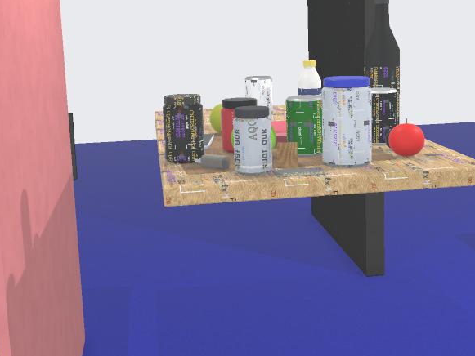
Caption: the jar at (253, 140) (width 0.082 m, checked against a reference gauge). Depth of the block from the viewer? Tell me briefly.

Depth: 1.658 m.

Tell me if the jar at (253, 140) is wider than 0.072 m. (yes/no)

yes

